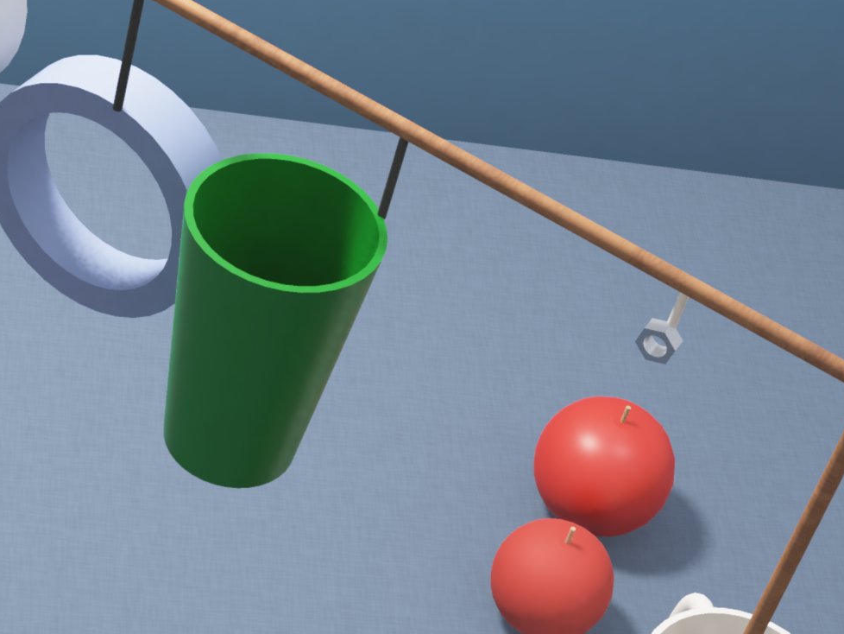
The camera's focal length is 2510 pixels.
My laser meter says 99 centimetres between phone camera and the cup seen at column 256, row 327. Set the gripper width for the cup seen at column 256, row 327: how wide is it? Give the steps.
Depth ≈ 99.0 cm, as given
Edges: (177, 284), (339, 356)
Apparent size = √((339 - 177)² + (356 - 284)²) = 177 px
Physical size = depth · apparent size / focal length = 99.0 · 177 / 2510 = 7.0 cm
